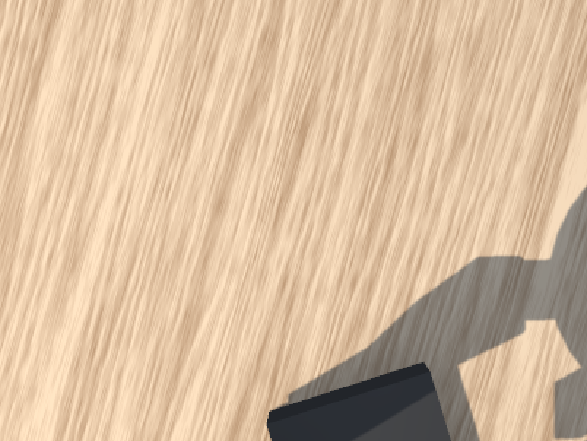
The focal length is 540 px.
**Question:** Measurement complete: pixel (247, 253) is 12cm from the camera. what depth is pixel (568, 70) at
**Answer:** Roughly 11.5cm.

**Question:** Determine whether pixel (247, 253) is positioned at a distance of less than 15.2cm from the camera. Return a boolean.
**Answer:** True

